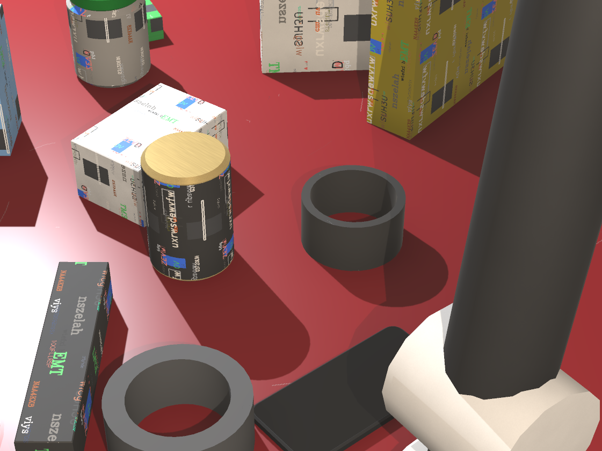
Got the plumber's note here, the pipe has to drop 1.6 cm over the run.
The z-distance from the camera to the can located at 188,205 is 97 cm.
